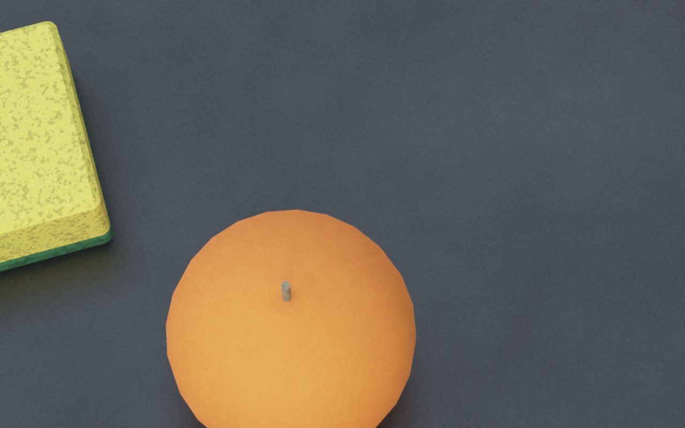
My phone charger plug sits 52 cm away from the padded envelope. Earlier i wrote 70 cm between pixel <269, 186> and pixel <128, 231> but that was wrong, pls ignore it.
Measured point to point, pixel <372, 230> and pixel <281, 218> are 6.4 cm apart.
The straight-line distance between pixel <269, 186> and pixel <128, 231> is 4.7 cm.
